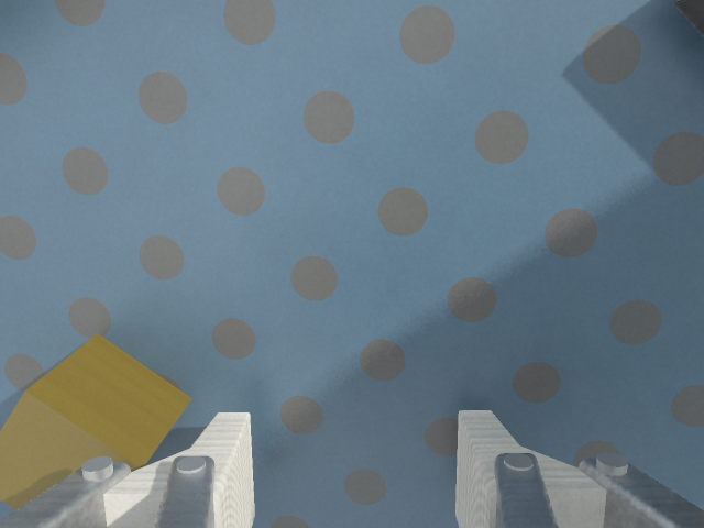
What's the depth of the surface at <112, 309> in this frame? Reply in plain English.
4.8 inches from the camera.
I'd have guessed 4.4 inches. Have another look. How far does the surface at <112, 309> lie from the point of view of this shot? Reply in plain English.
The camera is 4.8 inches from the surface at <112, 309>.
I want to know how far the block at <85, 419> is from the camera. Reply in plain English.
Somewhere near 4.1 inches.
